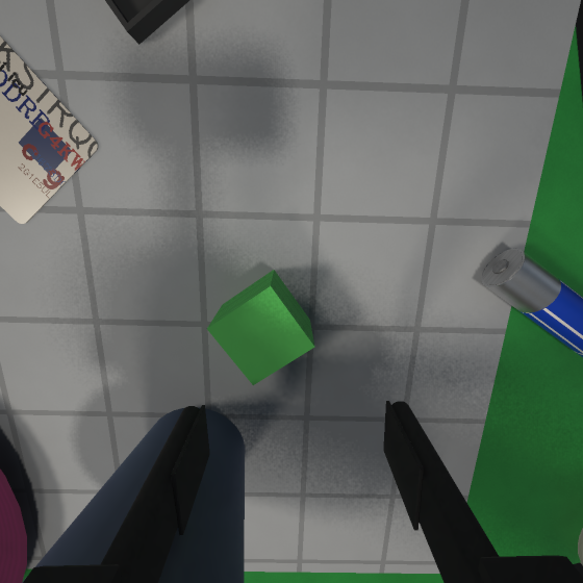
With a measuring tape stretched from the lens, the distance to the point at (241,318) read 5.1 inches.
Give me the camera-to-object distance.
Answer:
5.1 inches
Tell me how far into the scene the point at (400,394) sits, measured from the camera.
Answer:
6.9 inches
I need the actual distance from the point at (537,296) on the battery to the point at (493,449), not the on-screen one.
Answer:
4 inches
